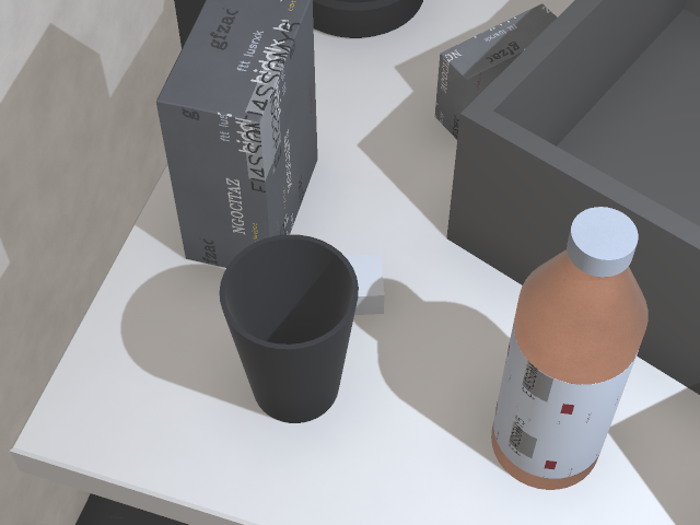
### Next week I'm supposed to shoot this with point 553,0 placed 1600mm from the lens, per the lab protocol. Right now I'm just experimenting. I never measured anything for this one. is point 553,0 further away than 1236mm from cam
No

